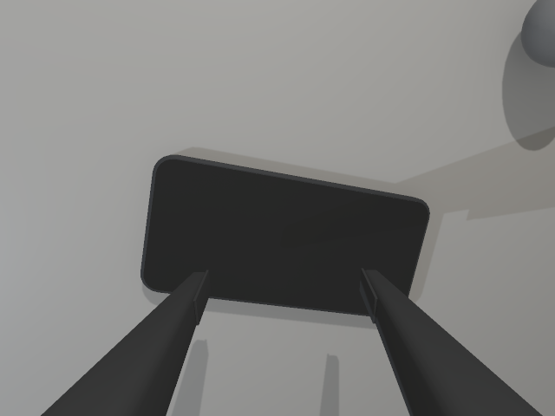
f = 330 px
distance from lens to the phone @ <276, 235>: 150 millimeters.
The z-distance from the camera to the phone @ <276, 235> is 150 millimeters.
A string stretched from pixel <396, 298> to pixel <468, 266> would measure 98 millimeters.
